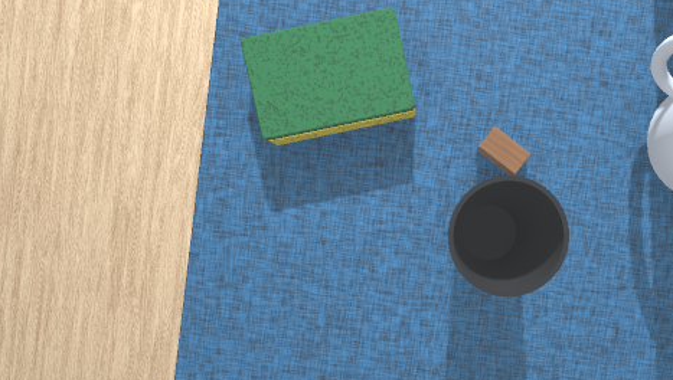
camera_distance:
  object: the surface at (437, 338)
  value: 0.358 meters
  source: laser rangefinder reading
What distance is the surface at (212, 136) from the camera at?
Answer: ~0.402 meters
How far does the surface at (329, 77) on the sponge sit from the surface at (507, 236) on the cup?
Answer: ~0.172 meters
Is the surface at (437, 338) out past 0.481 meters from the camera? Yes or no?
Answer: no
